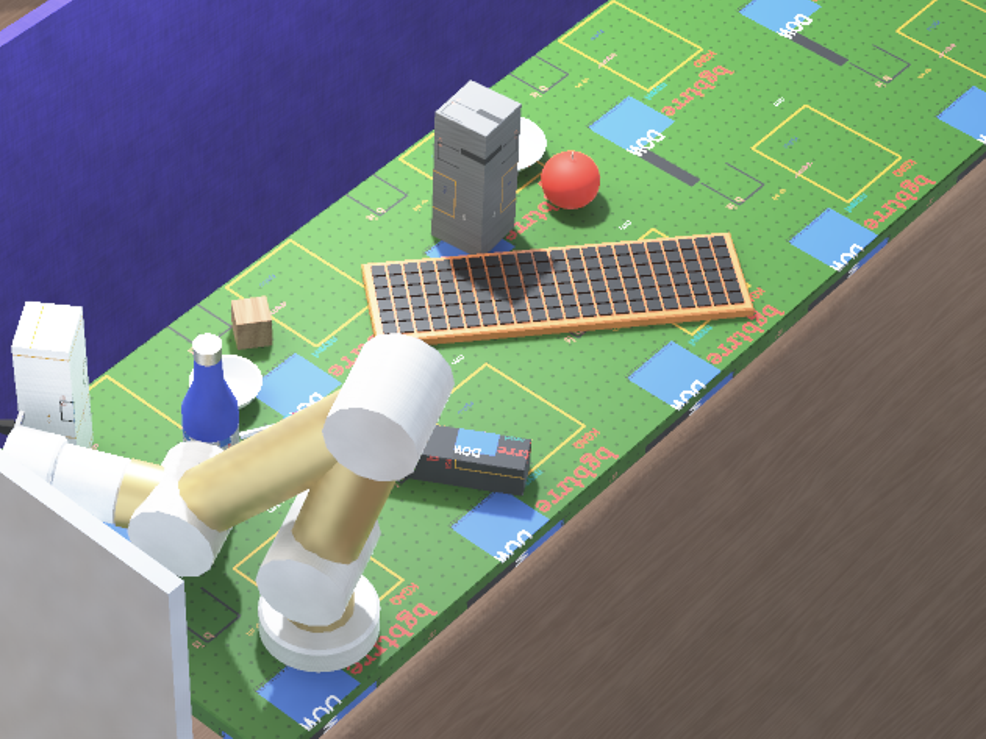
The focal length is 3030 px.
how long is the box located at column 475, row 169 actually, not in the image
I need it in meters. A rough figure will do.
0.2 metres

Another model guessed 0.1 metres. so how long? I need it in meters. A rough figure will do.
0.2 metres

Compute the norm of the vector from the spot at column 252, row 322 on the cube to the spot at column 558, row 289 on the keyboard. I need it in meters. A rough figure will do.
0.4 metres

